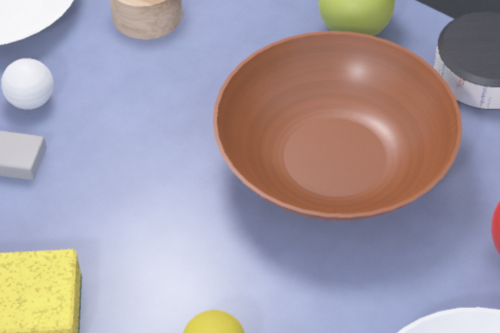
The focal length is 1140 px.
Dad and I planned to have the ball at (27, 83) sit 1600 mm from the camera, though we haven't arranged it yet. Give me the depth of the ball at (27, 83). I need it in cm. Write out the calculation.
Physical size ≈ 3.9 cm
Edge pixels: (8, 65), (45, 102)
Size in the image = √((45 - 8)² + (102 - 65)²) = 52 px
Depth = focal length · physical size / size in the image = 1140 · 3.9 / 52 = 85.5 cm
